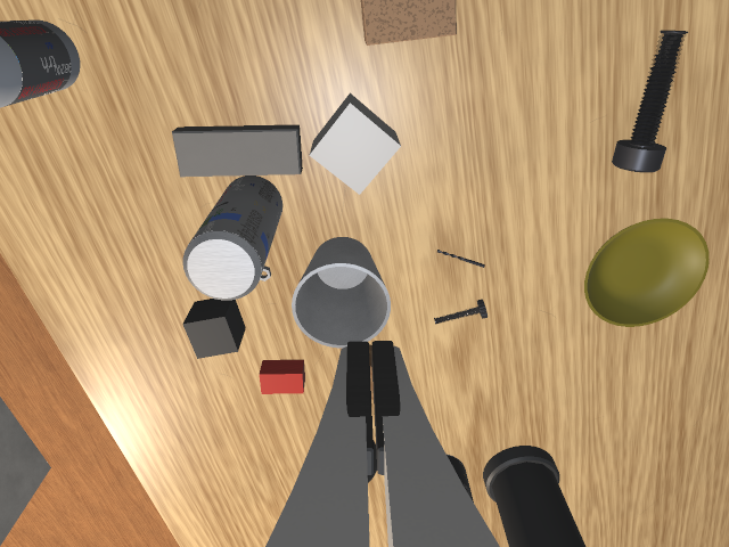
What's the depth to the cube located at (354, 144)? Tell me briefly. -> The depth of the cube located at (354, 144) is 38.9 cm.
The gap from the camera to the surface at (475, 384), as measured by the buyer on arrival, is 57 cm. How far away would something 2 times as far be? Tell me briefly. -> That would be 114 cm.
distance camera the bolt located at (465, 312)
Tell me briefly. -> The bolt located at (465, 312) sits 51.1 cm from the camera.
